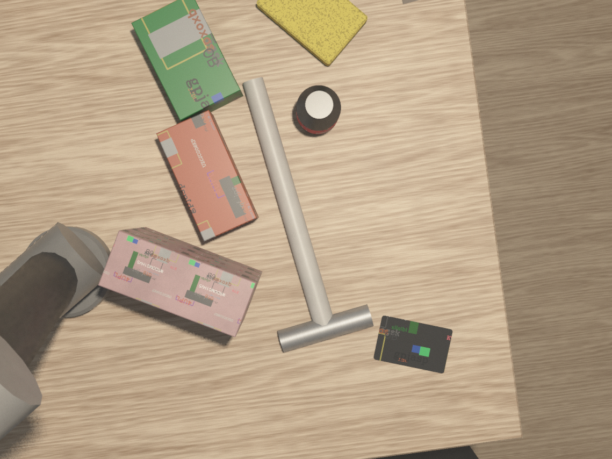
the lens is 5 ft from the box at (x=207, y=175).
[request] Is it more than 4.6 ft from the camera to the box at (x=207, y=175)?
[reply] yes
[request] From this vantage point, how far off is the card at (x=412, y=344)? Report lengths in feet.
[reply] 5.3
